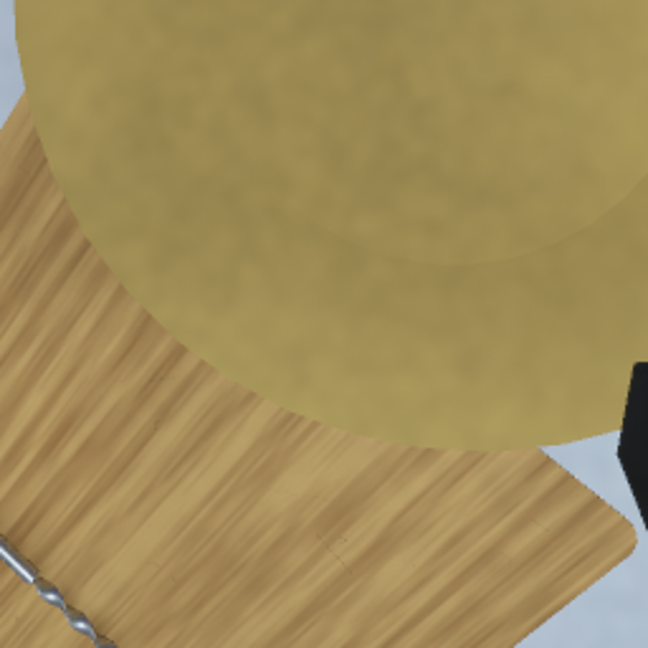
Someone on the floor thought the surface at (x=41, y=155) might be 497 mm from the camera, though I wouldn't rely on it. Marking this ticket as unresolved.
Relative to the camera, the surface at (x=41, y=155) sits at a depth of 275 mm.
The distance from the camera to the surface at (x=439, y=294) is 257 mm.
